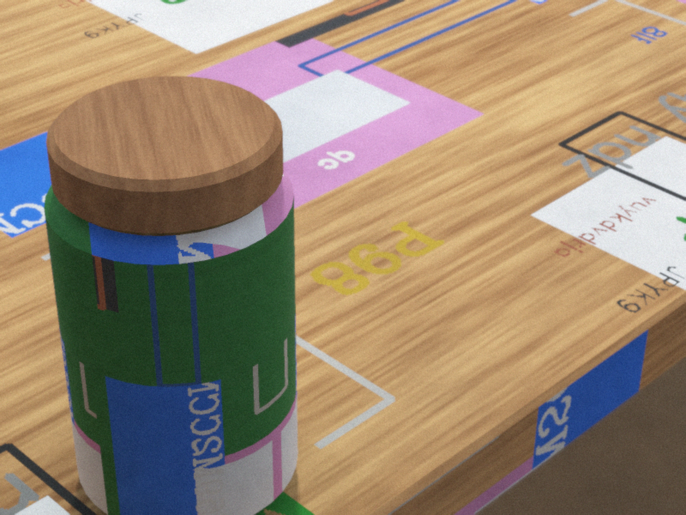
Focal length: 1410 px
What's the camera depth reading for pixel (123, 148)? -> 32.9cm.
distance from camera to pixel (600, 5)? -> 67.7cm.
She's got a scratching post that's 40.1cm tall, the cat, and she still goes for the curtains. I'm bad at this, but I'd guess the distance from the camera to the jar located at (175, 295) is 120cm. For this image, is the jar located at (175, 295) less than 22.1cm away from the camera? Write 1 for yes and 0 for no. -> 0
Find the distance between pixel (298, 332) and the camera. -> 45.6cm.
